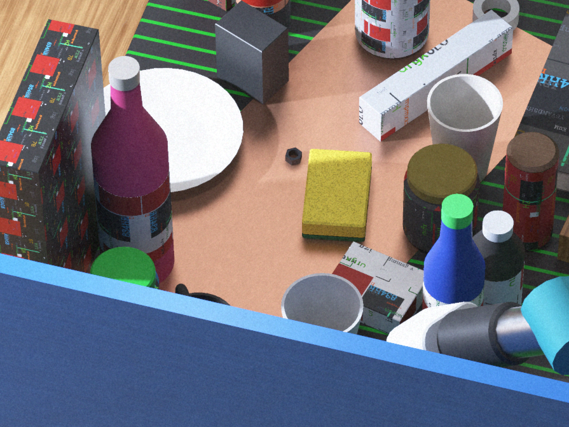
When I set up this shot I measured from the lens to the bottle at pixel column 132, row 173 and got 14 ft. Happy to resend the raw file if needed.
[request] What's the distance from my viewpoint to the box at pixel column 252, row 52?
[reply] The depth is 15 ft.
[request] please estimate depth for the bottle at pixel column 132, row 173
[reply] The depth is 14 ft.
